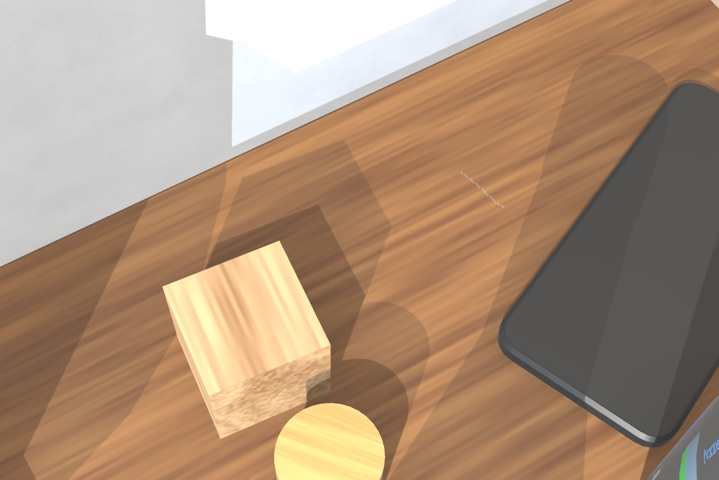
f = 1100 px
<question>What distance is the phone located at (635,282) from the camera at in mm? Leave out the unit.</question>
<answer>390</answer>
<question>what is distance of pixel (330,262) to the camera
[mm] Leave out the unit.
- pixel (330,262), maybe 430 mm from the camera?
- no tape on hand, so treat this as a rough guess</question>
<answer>401</answer>
